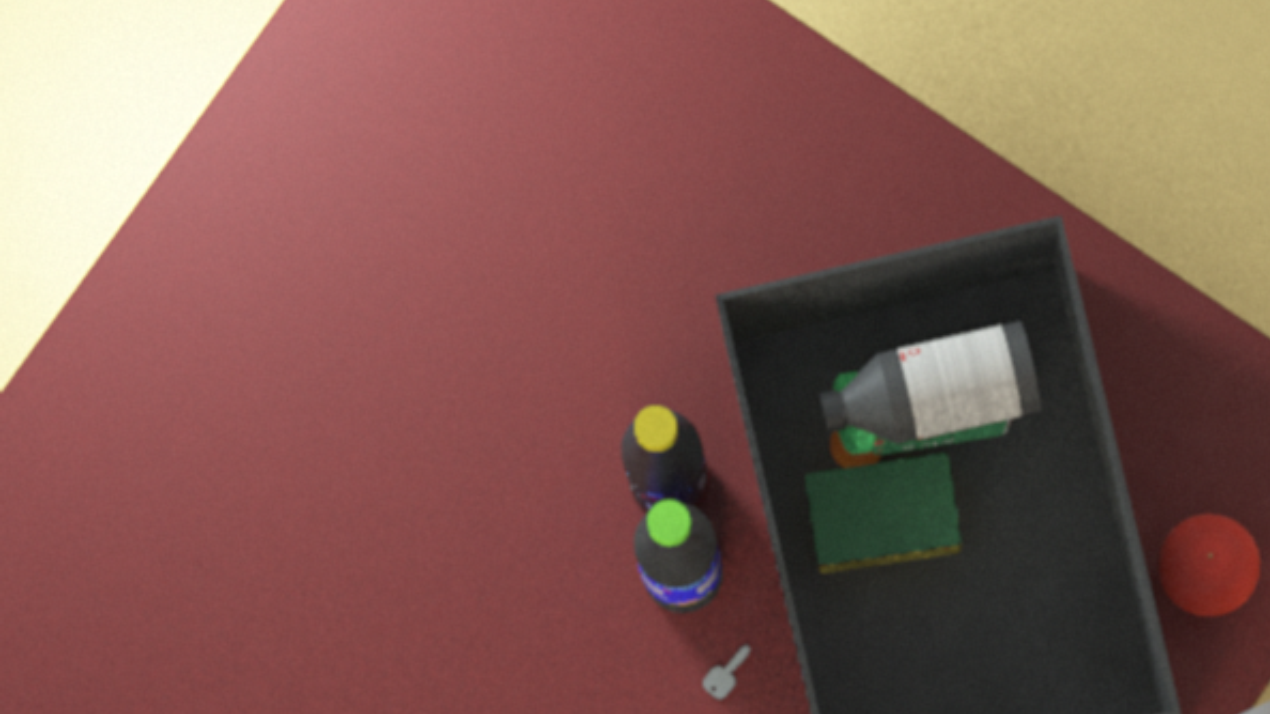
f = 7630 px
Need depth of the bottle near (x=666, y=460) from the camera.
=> 555 cm
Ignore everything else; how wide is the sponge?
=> 7 cm
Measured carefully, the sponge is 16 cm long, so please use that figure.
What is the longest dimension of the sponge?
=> 16 cm
